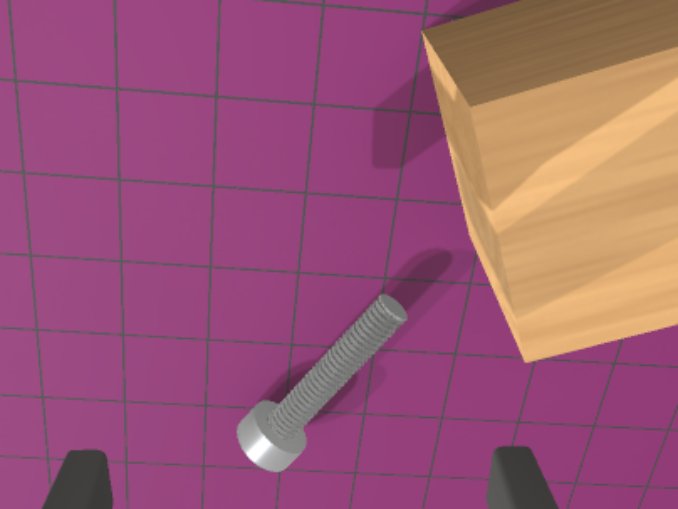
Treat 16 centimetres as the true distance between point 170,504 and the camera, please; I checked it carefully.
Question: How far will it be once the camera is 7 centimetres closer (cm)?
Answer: 9 centimetres

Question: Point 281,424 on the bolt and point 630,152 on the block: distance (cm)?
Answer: 7.9 centimetres

